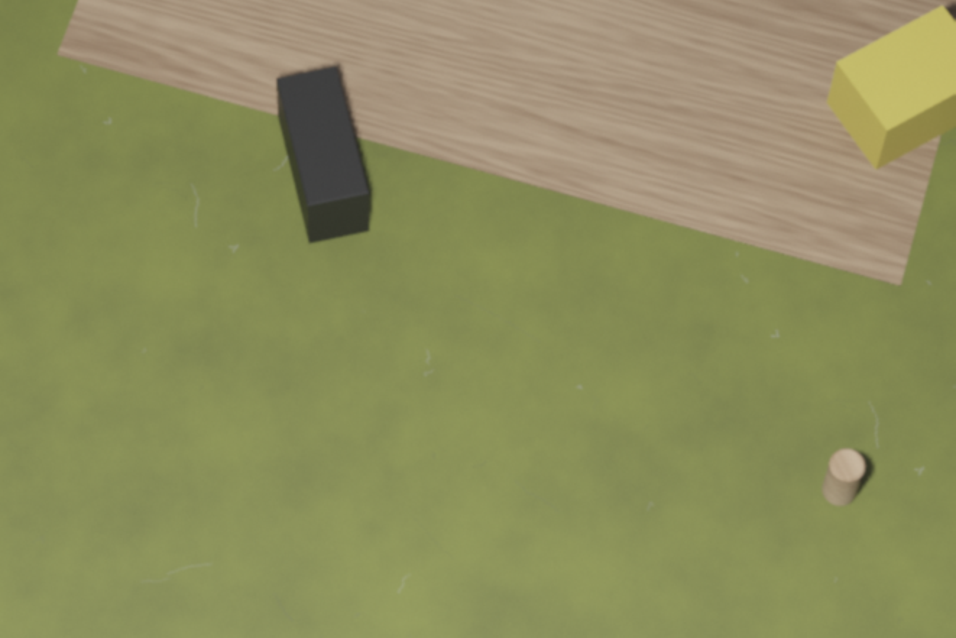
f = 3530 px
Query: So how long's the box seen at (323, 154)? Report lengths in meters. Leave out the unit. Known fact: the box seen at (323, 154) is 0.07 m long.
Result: 0.07
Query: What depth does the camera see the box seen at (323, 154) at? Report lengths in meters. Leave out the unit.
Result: 1.46
